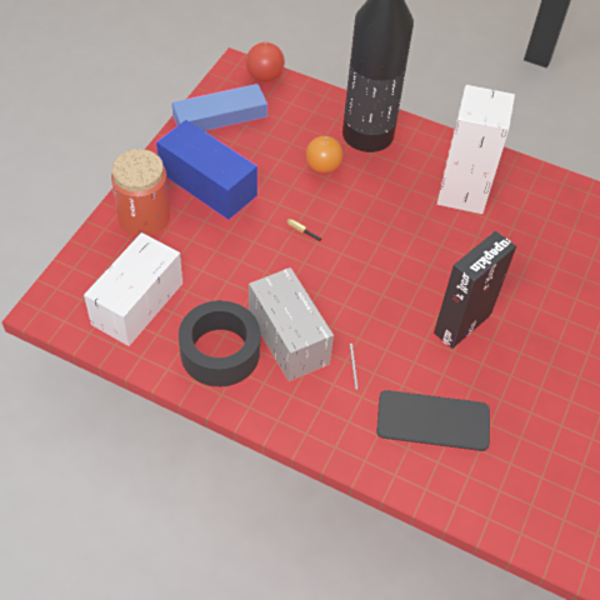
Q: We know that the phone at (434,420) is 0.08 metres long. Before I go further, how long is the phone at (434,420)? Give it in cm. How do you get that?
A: Actual size = 8.0 cm (as stated)
Answer: 8.0 cm
